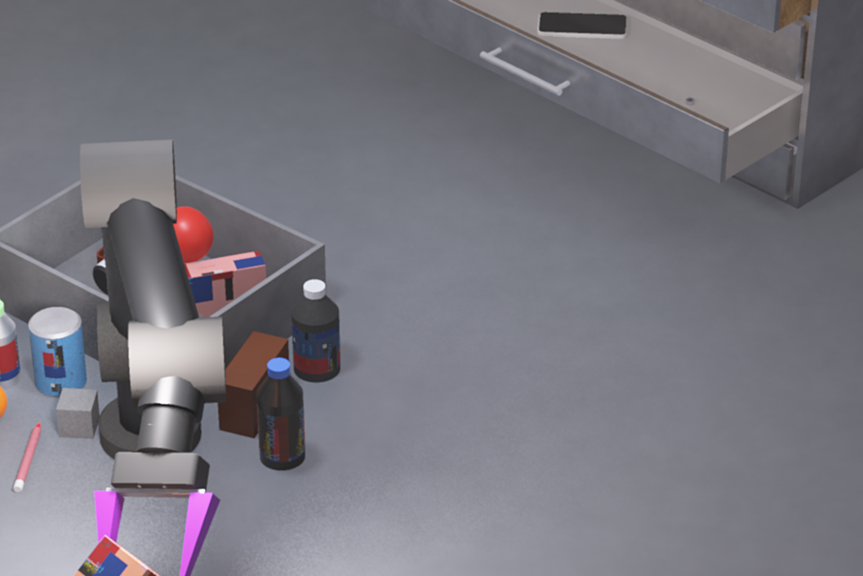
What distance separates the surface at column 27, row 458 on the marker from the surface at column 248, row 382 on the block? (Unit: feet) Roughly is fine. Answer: 1ft
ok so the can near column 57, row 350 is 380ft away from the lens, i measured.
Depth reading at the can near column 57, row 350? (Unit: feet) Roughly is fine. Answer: It looks closer to 12ft, so I'd double-check that 380ft.
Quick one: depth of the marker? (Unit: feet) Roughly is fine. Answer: 12ft
